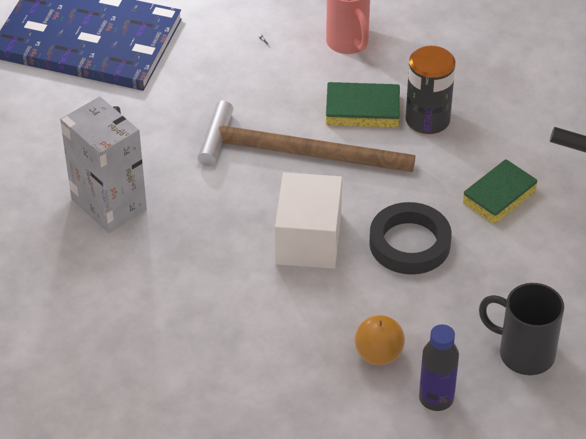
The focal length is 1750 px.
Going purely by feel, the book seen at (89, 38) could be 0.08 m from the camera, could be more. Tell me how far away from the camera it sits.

It's roughly 2.68 m from the lens.

